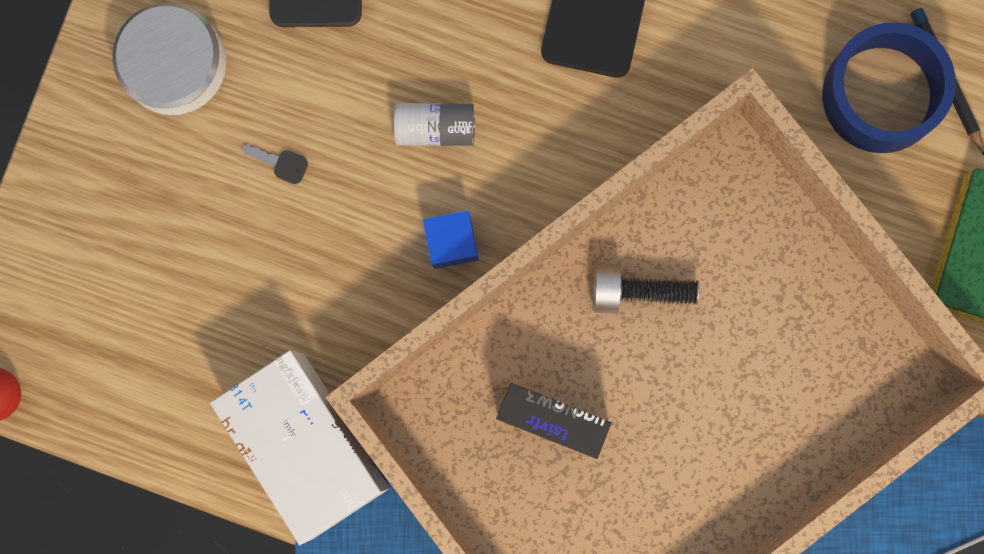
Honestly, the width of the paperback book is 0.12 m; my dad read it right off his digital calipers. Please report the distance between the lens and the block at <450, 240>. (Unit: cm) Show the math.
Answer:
Actual size ≈ 3.7 cm
Opposite edges: (427, 244), (474, 235)
Size in pixels = √((474 - 427)² + (244 - 235)²) = 48 px
Focal length ≈ 1590 px
Depth = focal length · actual size / size in pixels = 1590 · 3.7 / 48 = 122.6 cm
